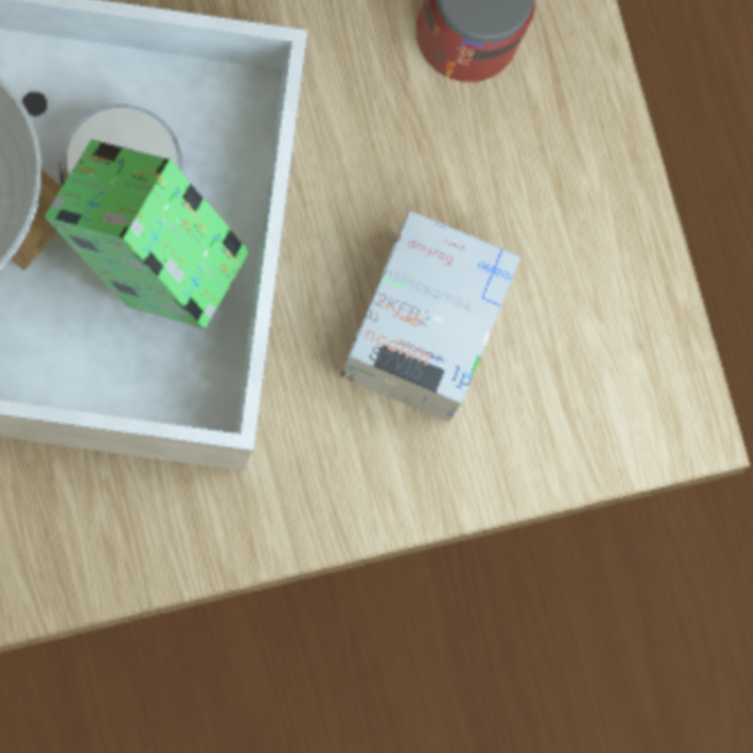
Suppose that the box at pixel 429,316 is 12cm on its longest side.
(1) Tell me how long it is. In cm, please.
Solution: 12cm
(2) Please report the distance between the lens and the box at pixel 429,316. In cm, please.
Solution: ~292cm
